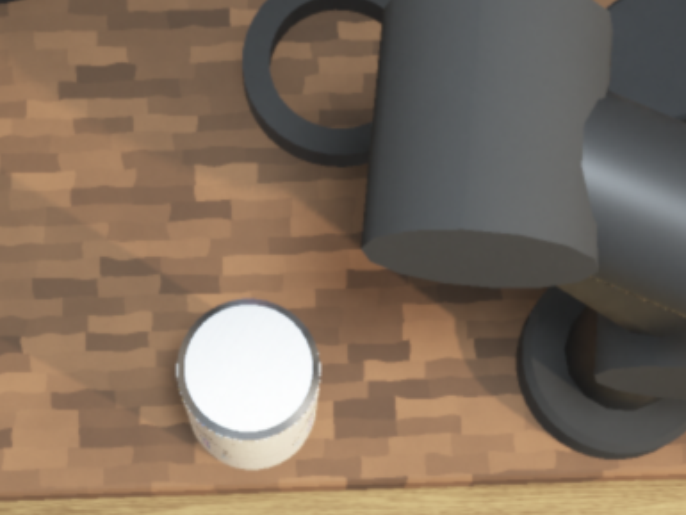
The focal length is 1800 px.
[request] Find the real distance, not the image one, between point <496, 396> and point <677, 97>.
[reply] 7.8 inches
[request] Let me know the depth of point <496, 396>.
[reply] 37.2 inches
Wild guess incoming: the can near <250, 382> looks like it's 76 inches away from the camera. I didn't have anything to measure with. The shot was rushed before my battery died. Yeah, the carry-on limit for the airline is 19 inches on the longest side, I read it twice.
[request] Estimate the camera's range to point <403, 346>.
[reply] 37.4 inches
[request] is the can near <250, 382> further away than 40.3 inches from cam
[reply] no
